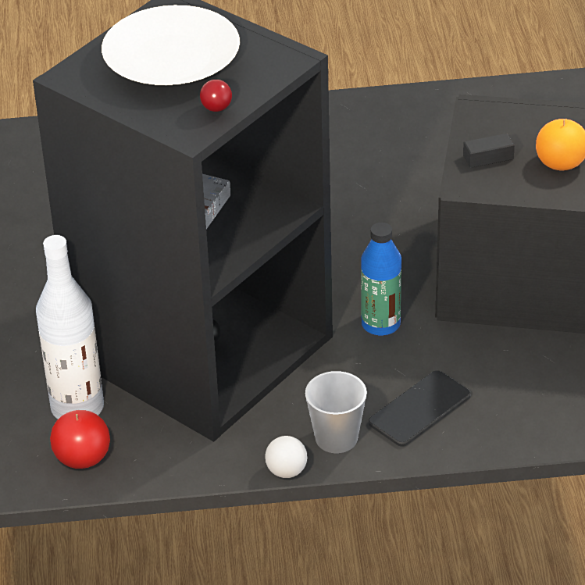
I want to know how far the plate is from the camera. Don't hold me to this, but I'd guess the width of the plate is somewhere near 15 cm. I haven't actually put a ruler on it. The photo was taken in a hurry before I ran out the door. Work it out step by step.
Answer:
Actual size ≈ 17.7 cm
Opposite edges: (101, 45), (238, 45)
Apparent size = 238 − 101 = 137 px
Focal length ≈ 2020 px
Depth = focal length × actual size ÷ apparent size = 2020 × 17.7 ÷ 137 = 261.0 cm
